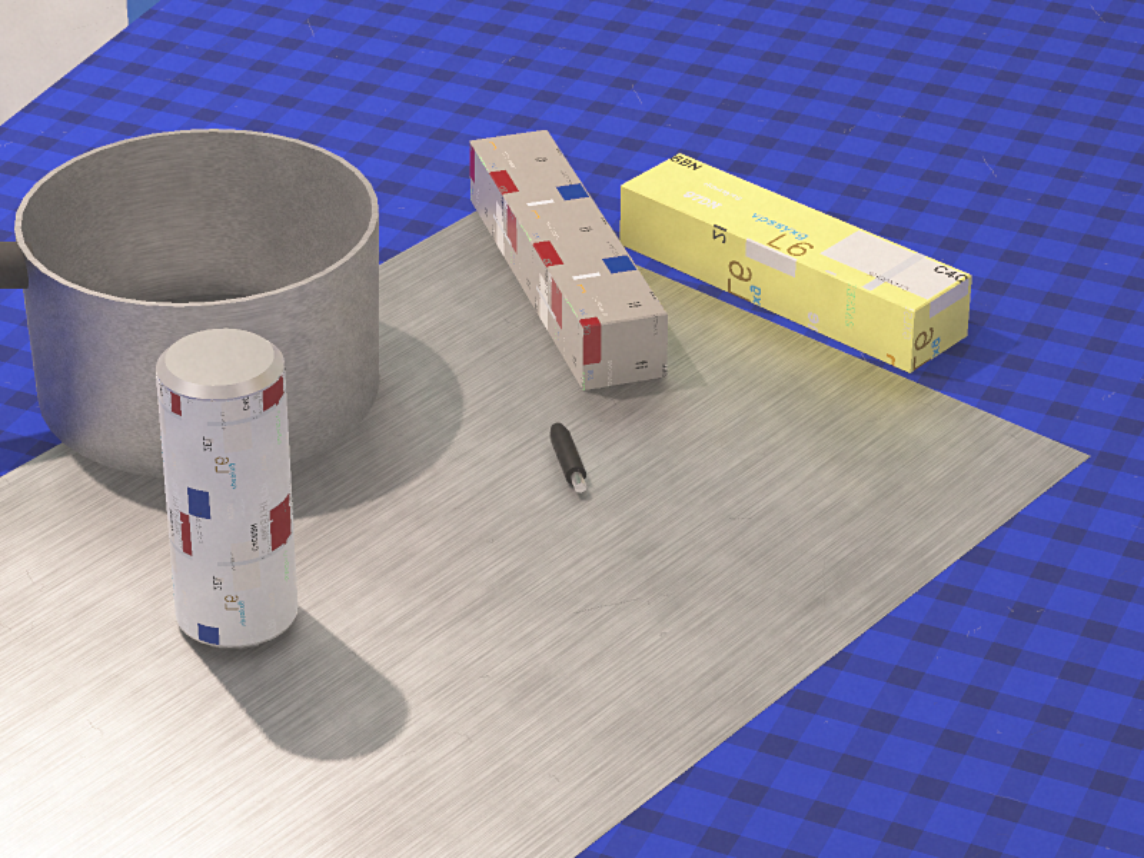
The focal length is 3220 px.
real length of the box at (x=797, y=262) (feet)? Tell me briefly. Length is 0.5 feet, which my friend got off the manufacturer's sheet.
That's given as 0.5 feet.
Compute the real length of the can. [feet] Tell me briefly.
0.4 feet end to end.
